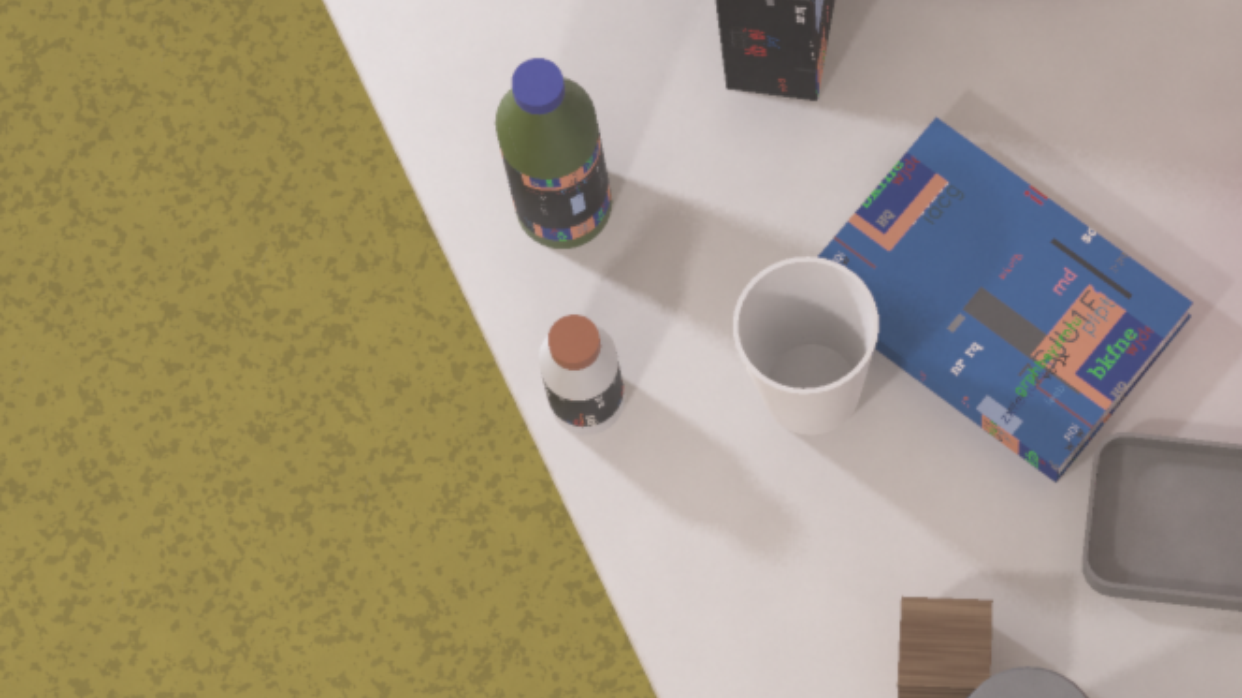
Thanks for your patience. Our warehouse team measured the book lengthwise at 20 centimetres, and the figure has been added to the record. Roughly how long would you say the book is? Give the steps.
True size ≈ 20.0 cm, as given
There's nothing to calculate: the length is 20.0 cm.
